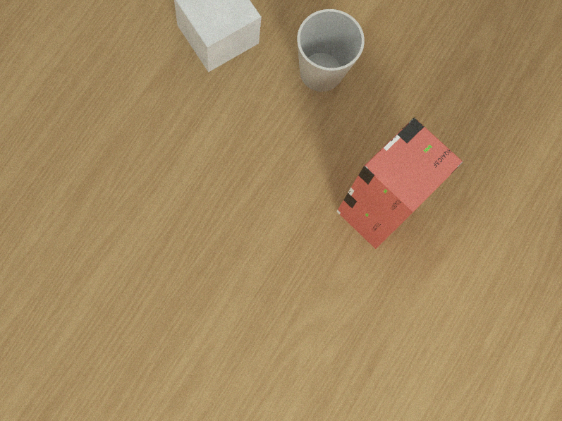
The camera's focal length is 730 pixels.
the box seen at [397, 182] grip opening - 64 millimeters
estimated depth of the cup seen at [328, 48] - 911 millimeters
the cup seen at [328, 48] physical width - 80 millimeters
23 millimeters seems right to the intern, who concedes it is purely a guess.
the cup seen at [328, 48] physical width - 80 millimeters
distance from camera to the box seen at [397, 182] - 700 millimeters
